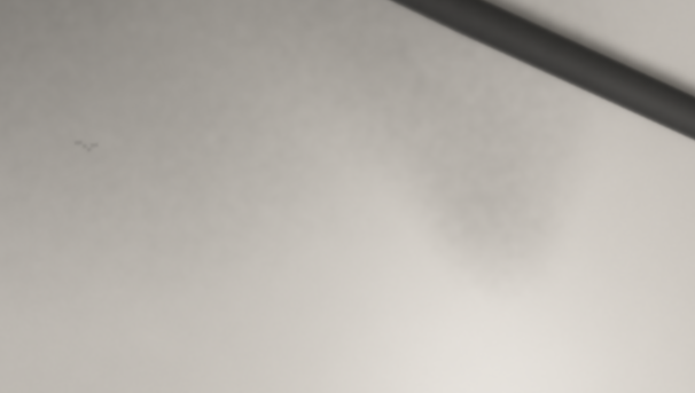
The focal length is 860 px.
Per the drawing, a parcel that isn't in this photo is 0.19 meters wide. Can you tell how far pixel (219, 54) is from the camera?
0.142 meters

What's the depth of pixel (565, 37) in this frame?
0.142 meters

